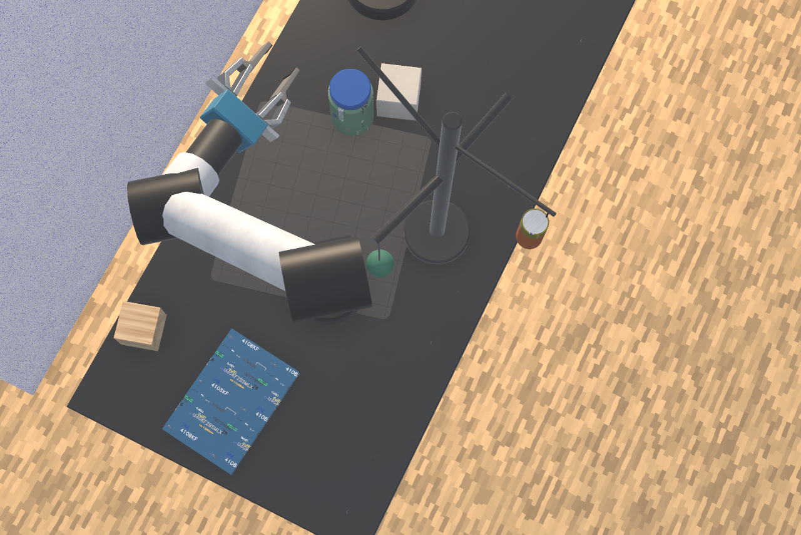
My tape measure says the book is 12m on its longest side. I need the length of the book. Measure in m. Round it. 12m can't be right. It looks like about 0.2m.
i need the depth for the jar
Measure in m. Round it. 1.7m.
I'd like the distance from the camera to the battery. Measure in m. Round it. 1.3m.
